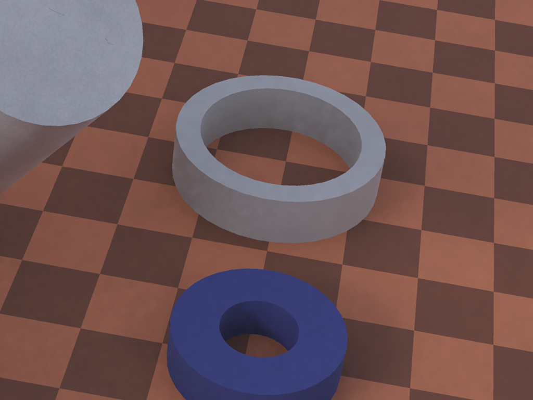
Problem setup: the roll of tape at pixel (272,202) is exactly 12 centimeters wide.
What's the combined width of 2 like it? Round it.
24 centimeters
